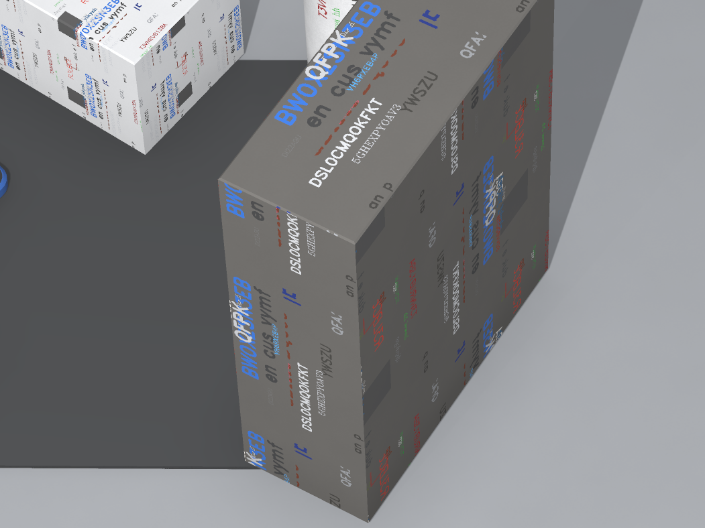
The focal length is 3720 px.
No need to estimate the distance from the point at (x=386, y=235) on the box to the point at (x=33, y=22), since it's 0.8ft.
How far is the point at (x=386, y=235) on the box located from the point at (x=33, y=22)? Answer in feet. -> 0.8ft.
